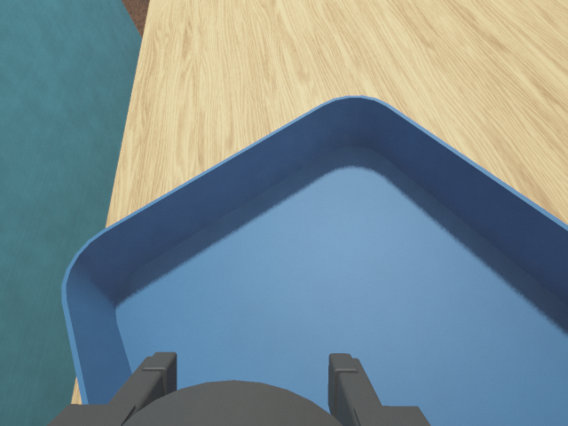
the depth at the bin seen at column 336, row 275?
Roughly 24.6 centimeters.
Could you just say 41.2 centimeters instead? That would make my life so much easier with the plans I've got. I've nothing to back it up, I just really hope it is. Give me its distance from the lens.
Roughly 24.6 centimeters.
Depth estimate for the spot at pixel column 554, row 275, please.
Roughly 20.4 centimeters.
